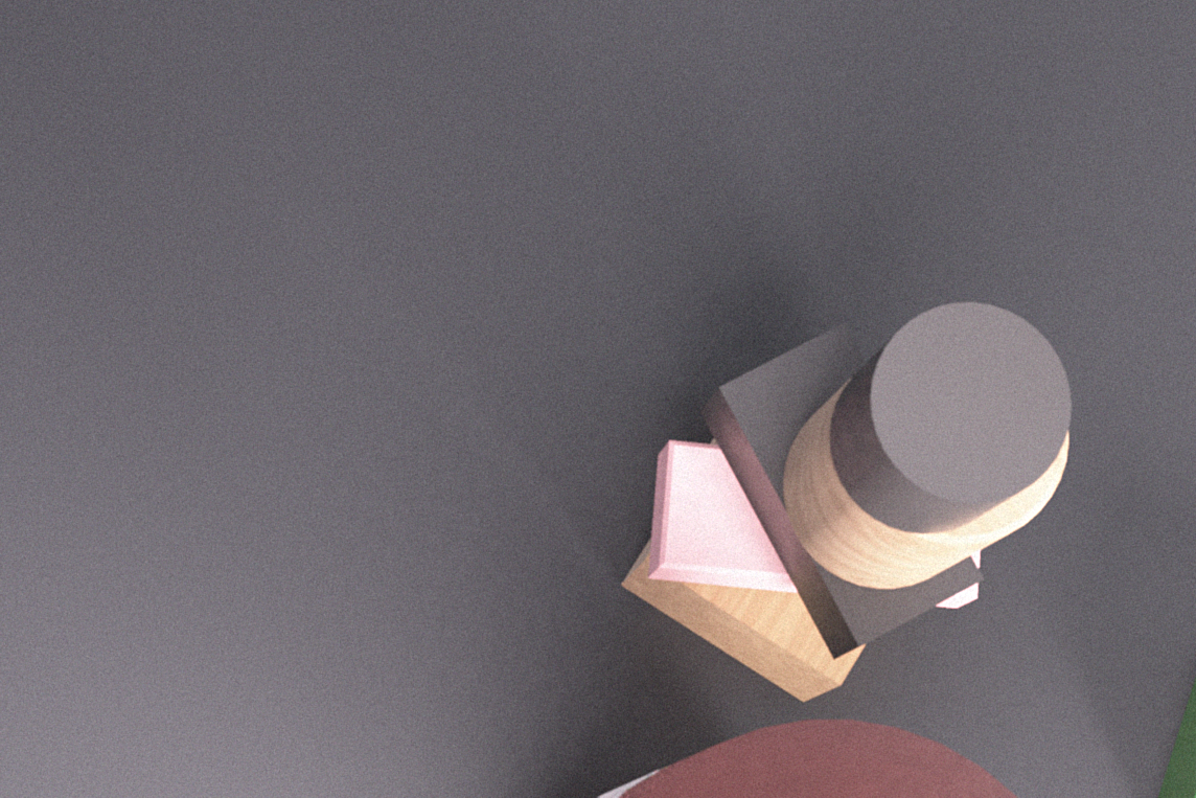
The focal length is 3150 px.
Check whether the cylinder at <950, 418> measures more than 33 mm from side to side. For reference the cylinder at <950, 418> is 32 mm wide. No.
